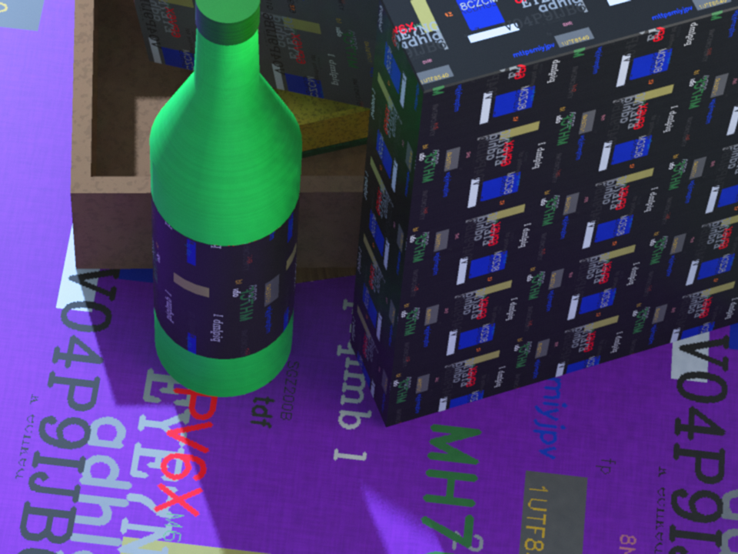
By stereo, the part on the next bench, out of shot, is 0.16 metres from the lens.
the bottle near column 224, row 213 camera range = 1.36 metres.
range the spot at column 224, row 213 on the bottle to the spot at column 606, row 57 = 0.21 metres.
